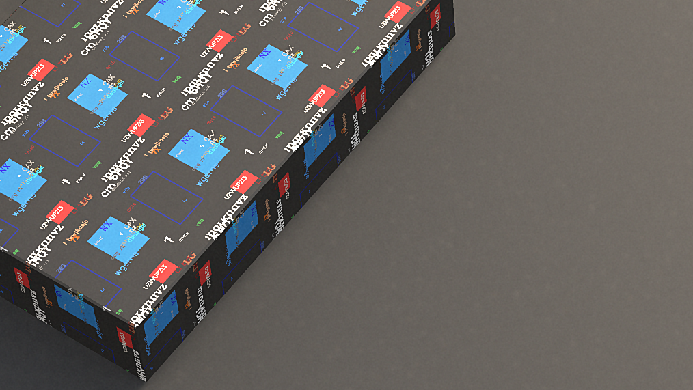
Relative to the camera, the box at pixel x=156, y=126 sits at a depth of 1.44 m.
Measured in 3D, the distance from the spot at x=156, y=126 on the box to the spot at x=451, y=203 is 0.12 m.
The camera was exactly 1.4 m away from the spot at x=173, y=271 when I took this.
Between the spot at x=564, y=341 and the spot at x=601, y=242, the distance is 0.05 m.
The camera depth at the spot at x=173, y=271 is 1.4 m.
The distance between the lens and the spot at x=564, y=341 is 1.41 m.
